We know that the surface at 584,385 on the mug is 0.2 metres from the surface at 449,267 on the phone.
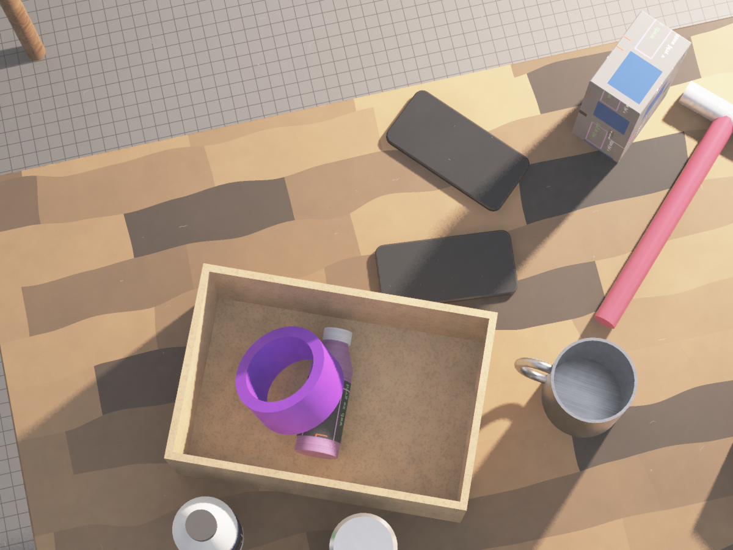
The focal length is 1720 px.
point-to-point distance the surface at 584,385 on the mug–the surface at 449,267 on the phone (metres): 0.2
